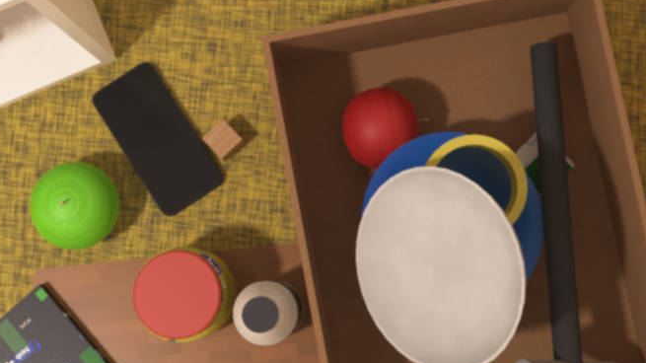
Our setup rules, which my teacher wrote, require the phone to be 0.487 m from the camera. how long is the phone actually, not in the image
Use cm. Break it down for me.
Depth ≈ 111.0 cm
Edge pixels: (118, 78), (197, 200)
Apparent size = √((197 - 118)² + (200 - 78)²) = 145 px
Focal length ≈ 1130 px
True size = depth × apparent size / focal length = 111.0 × 145 / 1130 = 14.2 cm
